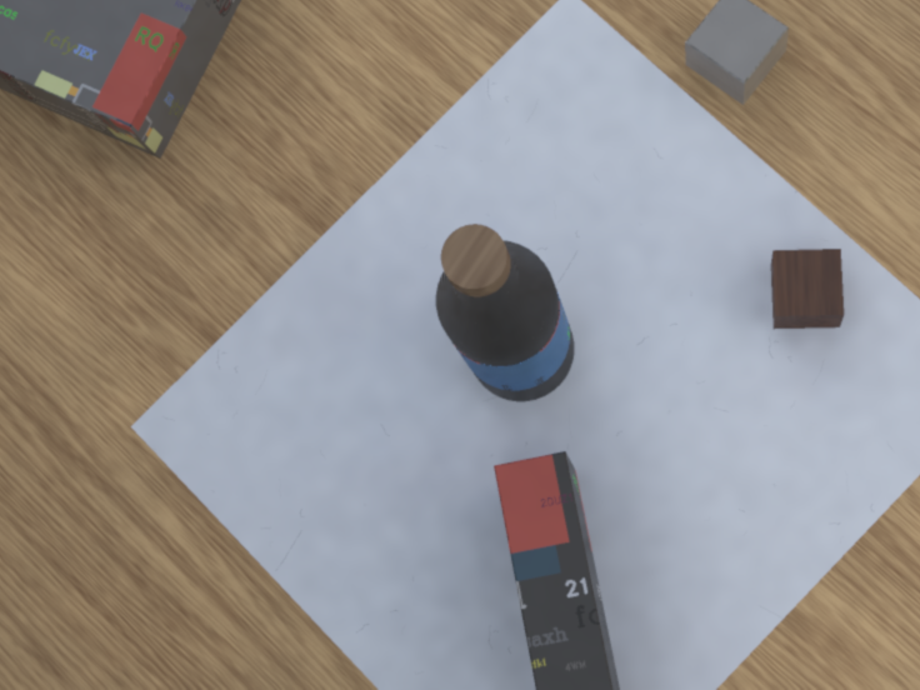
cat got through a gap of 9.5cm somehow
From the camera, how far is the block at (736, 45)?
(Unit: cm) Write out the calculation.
Physical span ≈ 4.6 cm
Edge pixels: (702, 21), (770, 69)
Span in pixels = √((770 − 702)² + (69 − 21)²) = 83 px
Focal length ≈ 1930 px
Depth = focal length × physical span ÷ span in pixels = 1930 × 4.6 ÷ 83 = 107.0 cm
